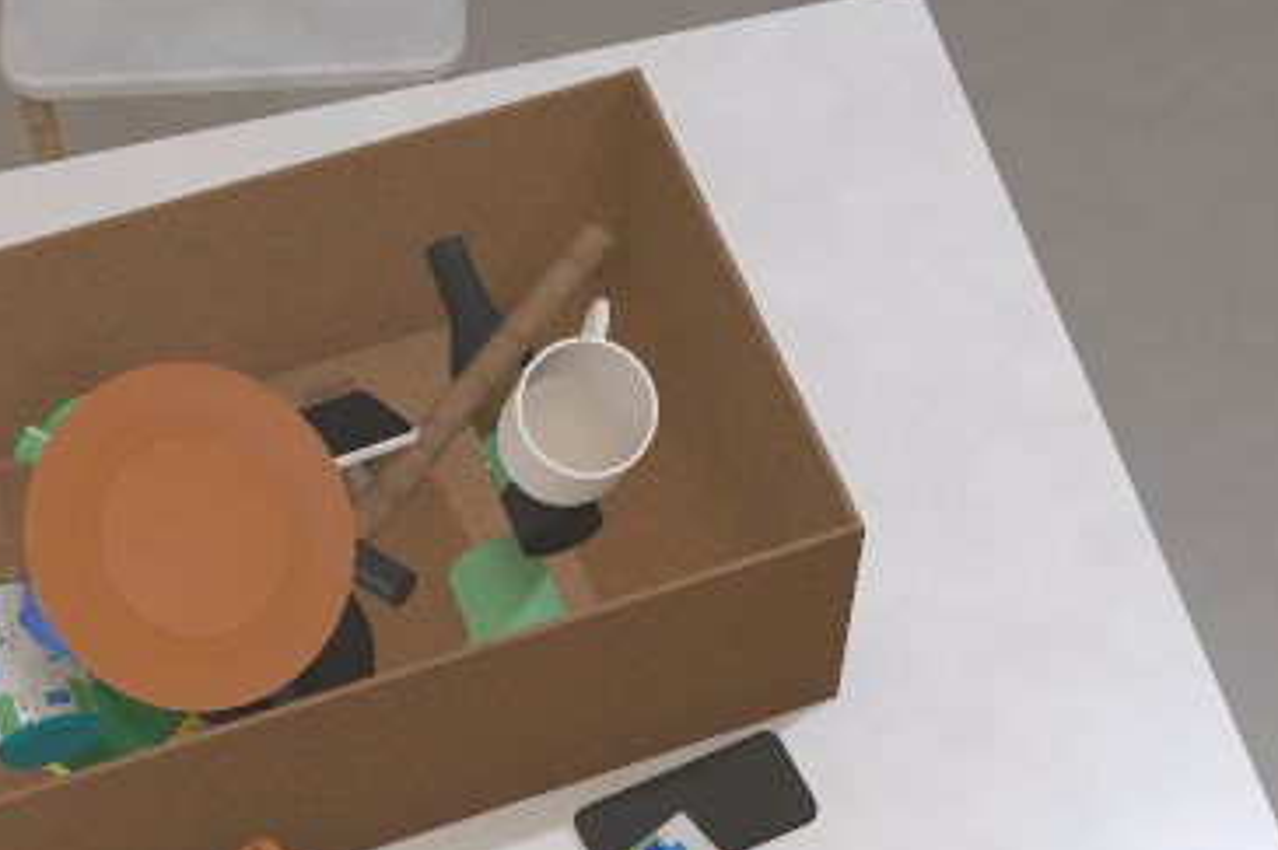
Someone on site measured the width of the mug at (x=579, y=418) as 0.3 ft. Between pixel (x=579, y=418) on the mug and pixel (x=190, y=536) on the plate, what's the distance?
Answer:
0.8 ft
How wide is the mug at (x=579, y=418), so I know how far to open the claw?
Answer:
0.3 ft
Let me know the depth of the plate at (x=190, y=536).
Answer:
4.8 ft
